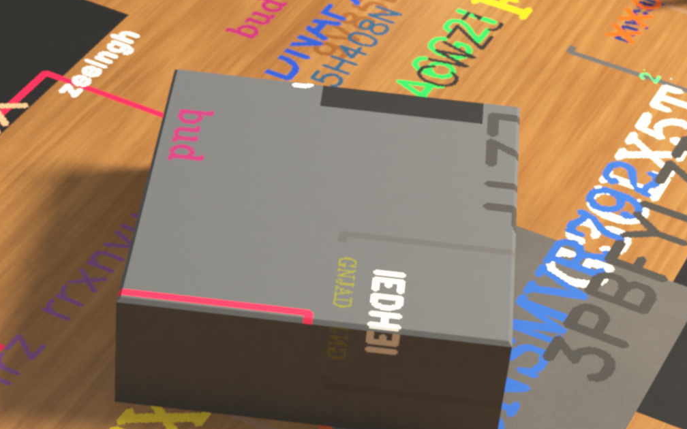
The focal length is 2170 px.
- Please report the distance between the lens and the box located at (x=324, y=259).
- About 0.439m.
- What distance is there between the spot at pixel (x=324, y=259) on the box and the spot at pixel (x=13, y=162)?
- About 0.098m.
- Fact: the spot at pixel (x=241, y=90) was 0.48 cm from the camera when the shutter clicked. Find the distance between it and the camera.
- I think there's been a mix-up: it looks like 0.482m, not 0.48 cm.
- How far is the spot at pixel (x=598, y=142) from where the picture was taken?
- About 0.526m.
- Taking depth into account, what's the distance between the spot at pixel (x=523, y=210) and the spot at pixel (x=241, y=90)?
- About 0.073m.
